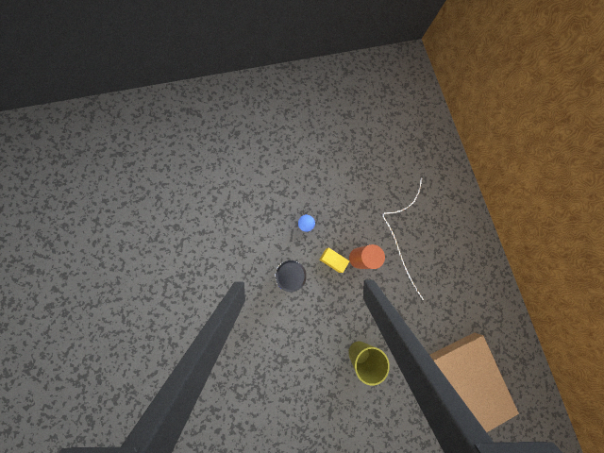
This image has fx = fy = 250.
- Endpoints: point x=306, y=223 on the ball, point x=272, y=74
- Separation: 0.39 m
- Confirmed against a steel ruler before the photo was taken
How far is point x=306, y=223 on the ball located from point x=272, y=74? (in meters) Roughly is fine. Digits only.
0.39
